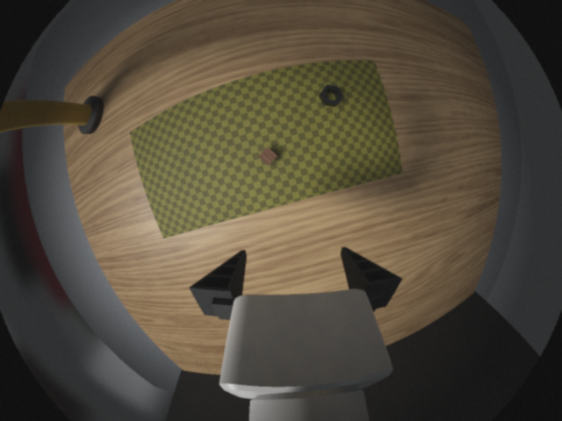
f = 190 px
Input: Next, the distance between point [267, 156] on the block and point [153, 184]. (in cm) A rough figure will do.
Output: approx. 22 cm
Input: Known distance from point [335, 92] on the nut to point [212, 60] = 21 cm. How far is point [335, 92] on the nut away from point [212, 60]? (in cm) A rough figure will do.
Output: 21 cm
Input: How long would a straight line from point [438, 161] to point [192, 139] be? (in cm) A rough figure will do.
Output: approx. 48 cm
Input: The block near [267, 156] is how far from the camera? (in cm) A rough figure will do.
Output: approx. 26 cm
